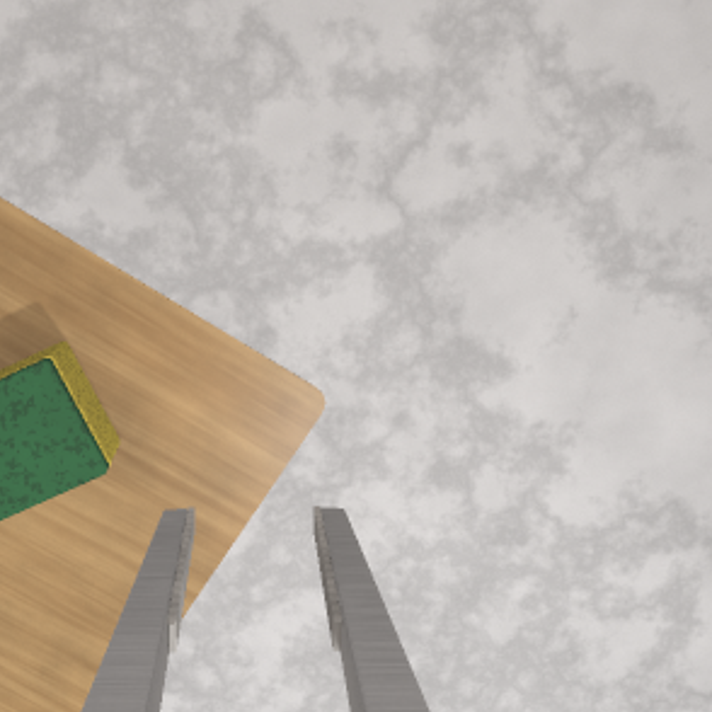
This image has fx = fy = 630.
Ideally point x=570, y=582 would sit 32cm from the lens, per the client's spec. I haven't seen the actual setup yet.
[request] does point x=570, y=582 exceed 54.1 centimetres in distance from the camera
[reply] No.
